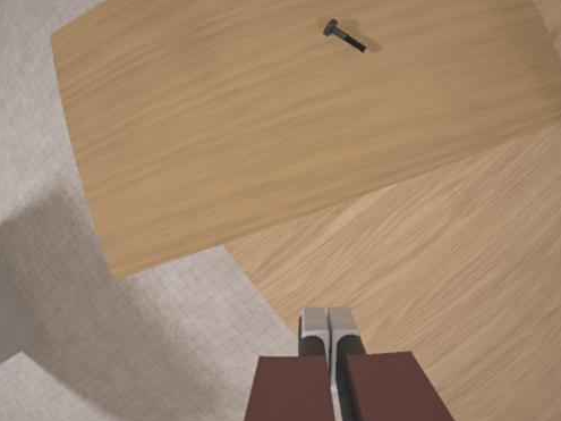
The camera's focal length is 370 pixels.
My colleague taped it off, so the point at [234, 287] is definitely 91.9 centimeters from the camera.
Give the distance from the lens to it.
91.9 centimeters
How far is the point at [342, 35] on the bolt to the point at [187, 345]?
About 90.6 centimeters
